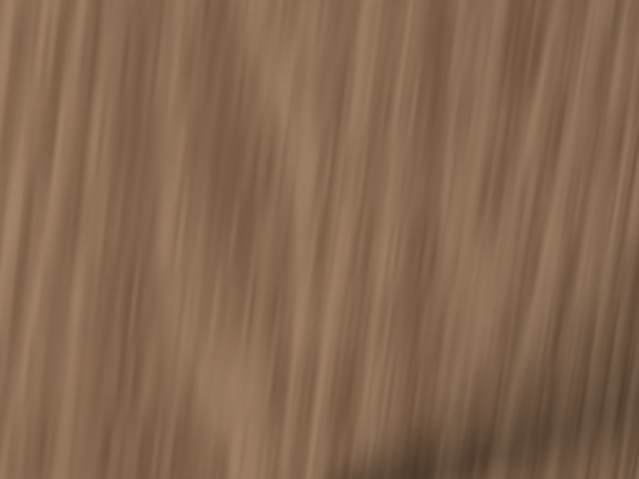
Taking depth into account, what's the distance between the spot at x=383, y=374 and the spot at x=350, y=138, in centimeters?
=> 4.7 cm
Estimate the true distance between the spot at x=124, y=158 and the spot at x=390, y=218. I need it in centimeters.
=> 5 cm
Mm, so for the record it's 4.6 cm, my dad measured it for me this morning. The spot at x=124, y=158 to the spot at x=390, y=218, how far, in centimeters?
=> 4.6 cm
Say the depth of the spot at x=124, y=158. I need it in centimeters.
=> 9.8 cm
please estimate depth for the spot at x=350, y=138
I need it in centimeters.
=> 10.5 cm
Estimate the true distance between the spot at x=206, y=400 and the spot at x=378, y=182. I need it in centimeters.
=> 4.8 cm
